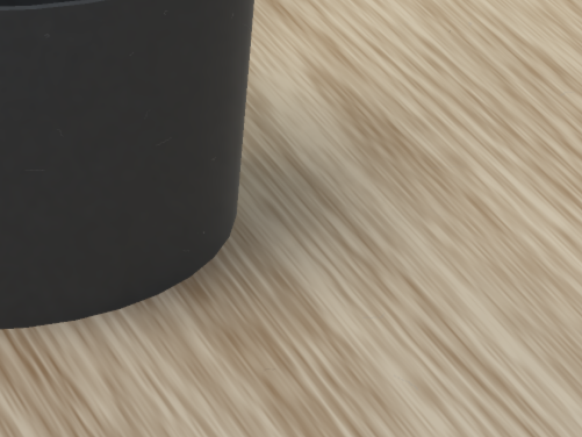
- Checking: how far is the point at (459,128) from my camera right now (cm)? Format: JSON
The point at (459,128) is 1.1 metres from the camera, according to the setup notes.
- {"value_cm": 110}
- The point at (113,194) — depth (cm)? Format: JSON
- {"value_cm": 93.6}
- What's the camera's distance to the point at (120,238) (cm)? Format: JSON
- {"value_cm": 94.6}
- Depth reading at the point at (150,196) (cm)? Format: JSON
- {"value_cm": 94.8}
